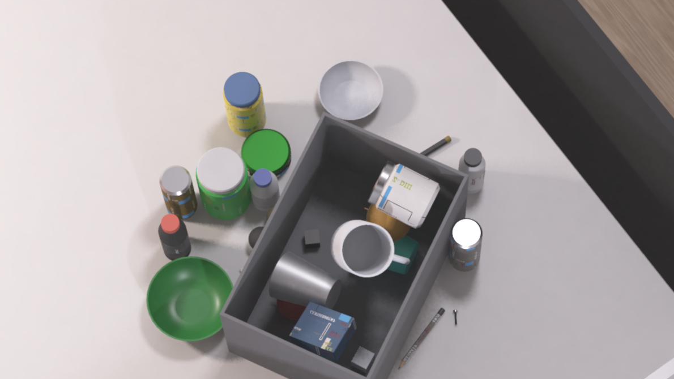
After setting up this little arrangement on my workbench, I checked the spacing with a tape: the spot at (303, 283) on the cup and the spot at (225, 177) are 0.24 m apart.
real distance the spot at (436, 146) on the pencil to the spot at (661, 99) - 1.25 m.
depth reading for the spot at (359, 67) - 4.34 m.
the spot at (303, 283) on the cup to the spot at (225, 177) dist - 0.24 m.
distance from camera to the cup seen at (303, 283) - 4.07 m.
